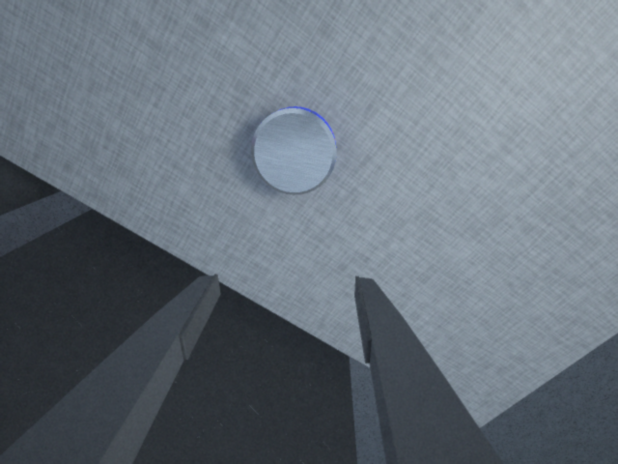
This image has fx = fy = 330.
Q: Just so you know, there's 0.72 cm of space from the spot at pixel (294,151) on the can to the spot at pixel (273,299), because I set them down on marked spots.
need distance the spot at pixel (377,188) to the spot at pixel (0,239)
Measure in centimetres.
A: 143.2 cm
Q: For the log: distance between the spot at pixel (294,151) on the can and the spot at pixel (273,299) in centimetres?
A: About 20.7 cm, going by the photo. Is 0.72 cm a typo?
